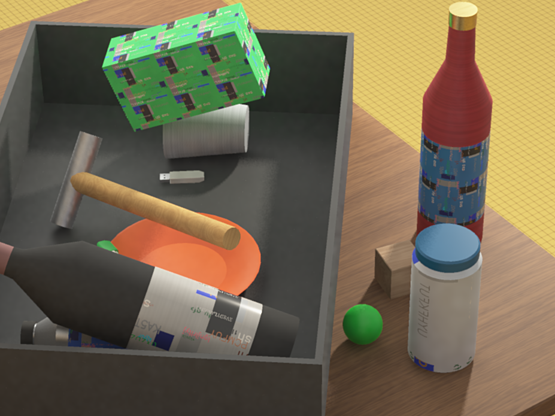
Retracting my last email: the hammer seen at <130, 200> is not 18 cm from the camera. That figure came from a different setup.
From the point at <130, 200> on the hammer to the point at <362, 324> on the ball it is 30 cm.
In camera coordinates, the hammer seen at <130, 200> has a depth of 200 cm.
